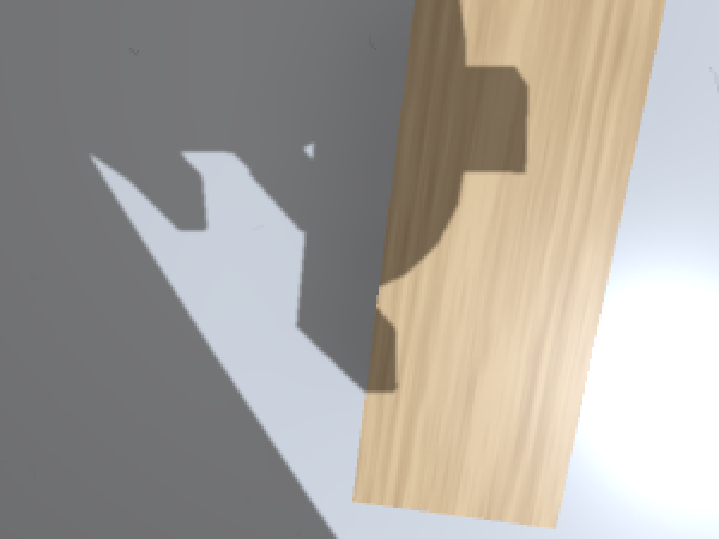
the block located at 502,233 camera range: 4.3 inches
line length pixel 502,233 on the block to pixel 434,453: 1.6 inches
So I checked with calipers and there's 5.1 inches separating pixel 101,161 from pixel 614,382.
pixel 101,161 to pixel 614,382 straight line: 5.1 inches
